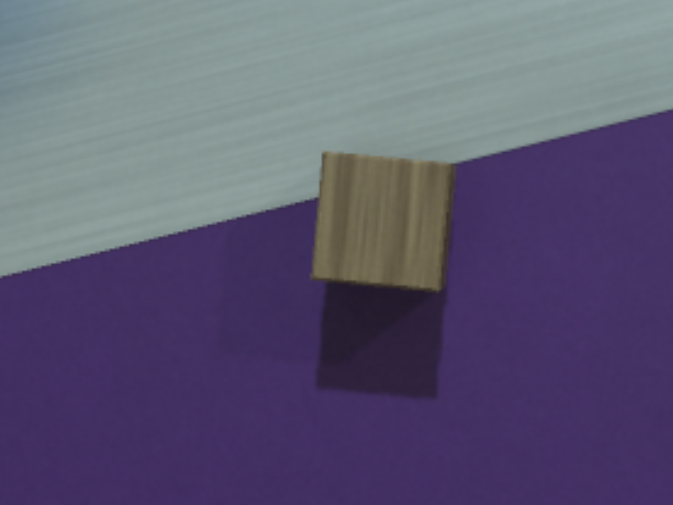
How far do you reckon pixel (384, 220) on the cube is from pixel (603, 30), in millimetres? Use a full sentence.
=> The Euclidean distance from pixel (384, 220) on the cube to pixel (603, 30) measures 61 mm.
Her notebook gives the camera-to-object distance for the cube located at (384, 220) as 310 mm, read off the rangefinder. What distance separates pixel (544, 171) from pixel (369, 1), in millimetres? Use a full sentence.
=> Measured point to point, pixel (544, 171) and pixel (369, 1) are 51 mm apart.
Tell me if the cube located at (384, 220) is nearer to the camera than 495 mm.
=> Yes
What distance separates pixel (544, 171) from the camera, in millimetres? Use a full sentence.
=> The camera sees pixel (544, 171) at a depth of 331 mm.
